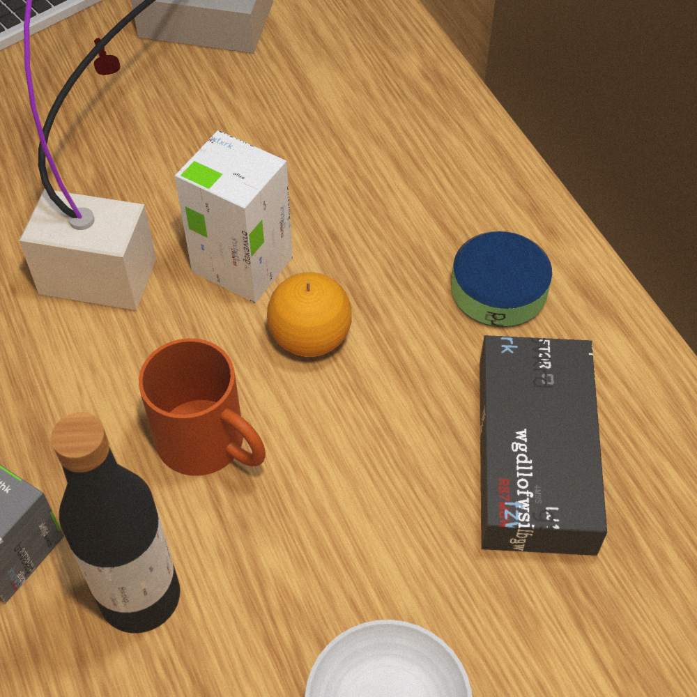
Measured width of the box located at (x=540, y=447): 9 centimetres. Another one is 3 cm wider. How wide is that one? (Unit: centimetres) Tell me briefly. That would be 12 cm.
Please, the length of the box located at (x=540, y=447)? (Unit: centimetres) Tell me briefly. The span of the box located at (x=540, y=447) along its longest direction is 17.5 cm.
